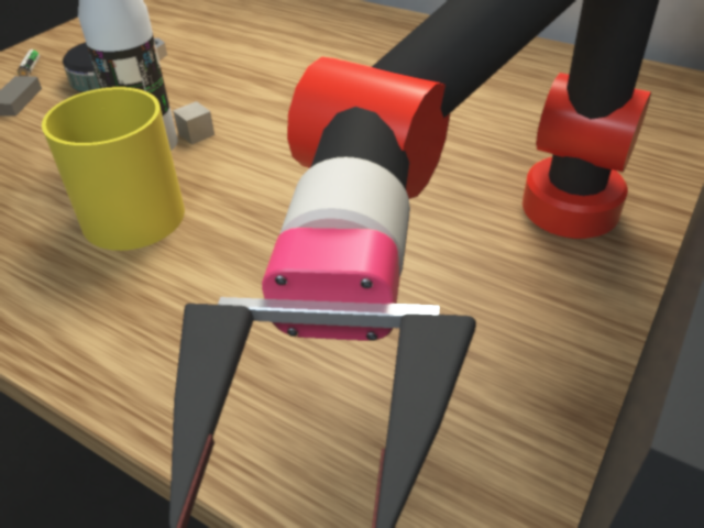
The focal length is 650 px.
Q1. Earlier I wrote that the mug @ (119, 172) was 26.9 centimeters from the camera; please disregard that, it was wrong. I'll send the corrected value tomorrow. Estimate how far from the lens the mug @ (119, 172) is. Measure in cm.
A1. Around 50.6 centimeters.

